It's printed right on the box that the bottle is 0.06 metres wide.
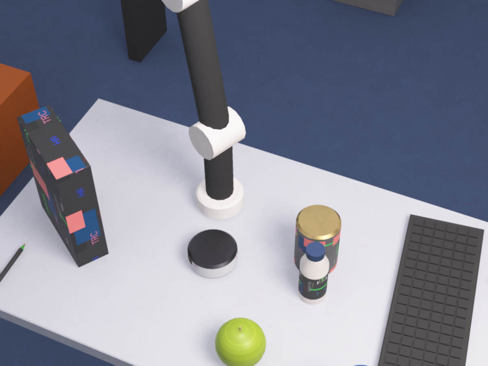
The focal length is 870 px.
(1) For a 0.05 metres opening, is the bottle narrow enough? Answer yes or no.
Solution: no
